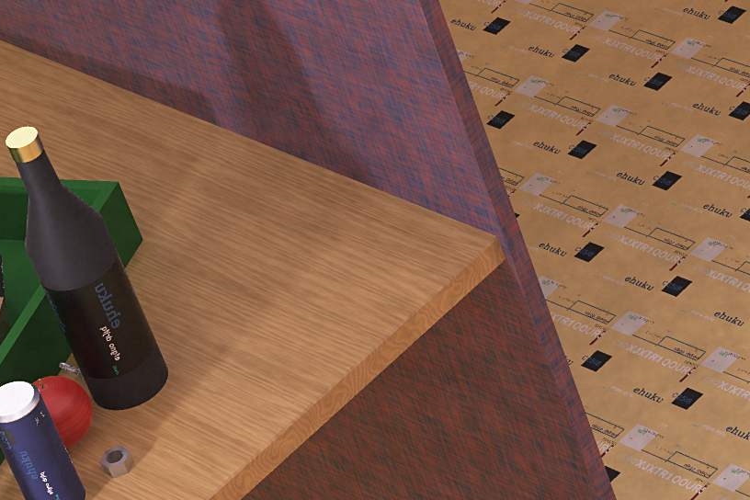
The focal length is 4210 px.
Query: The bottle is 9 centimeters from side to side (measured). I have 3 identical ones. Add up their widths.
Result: 27 centimeters
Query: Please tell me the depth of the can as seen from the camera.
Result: 455 centimeters
